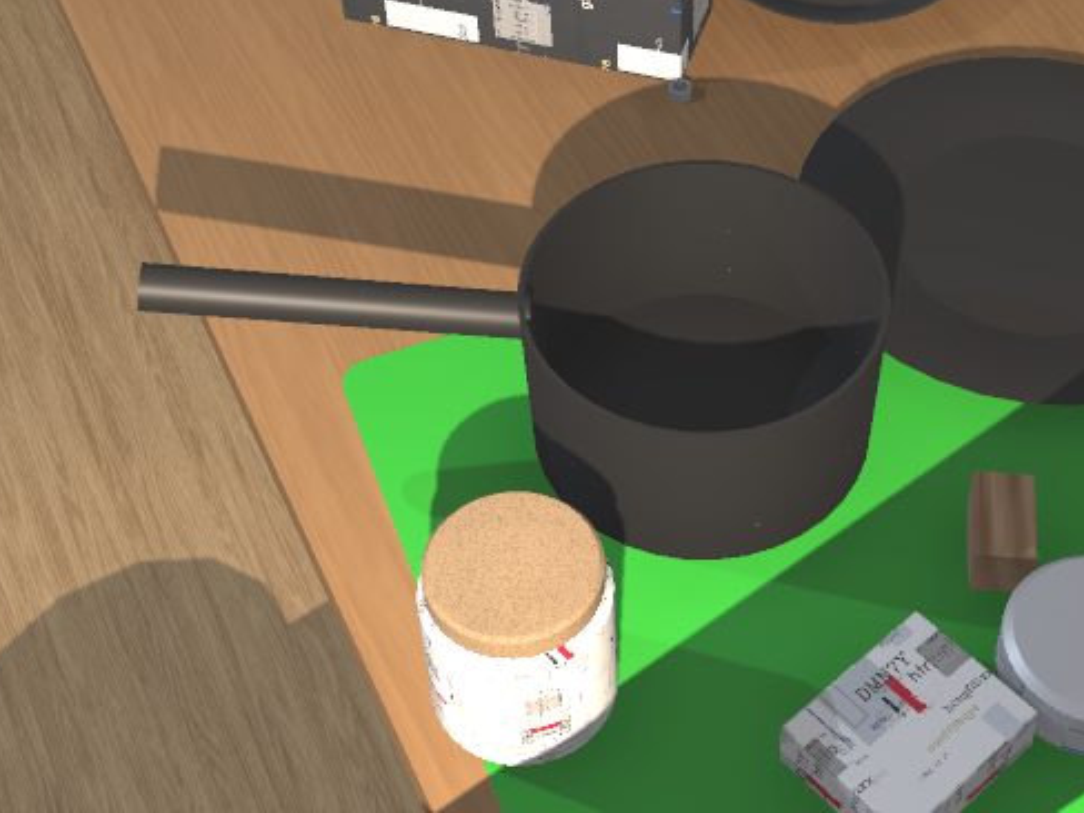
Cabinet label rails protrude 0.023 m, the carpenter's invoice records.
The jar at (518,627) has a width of 0.08 m.
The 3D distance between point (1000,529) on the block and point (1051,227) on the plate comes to 0.22 m.
